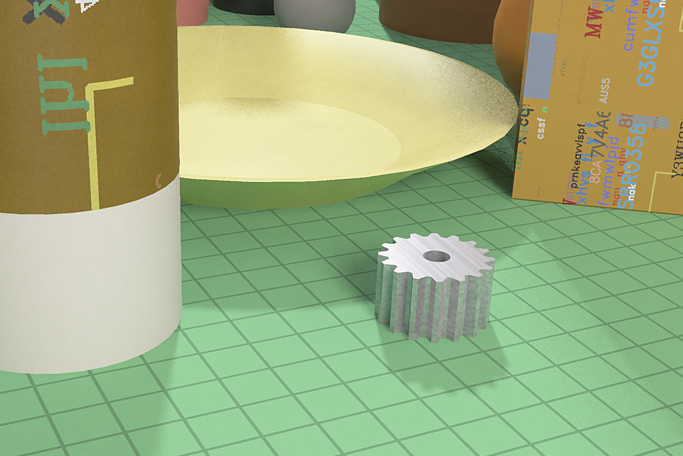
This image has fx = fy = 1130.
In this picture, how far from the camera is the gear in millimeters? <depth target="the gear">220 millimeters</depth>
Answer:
220 millimeters.
